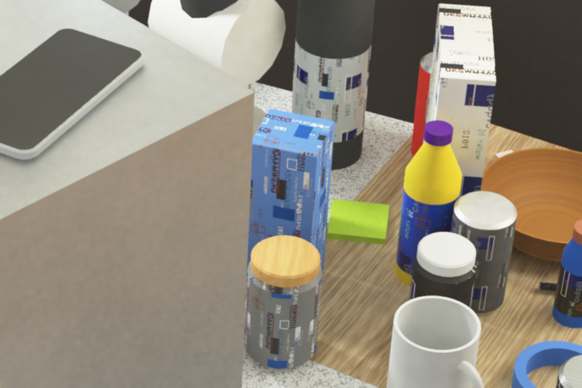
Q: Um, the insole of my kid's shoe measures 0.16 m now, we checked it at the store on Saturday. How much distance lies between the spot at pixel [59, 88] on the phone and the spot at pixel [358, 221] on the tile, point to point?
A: about 0.76 m
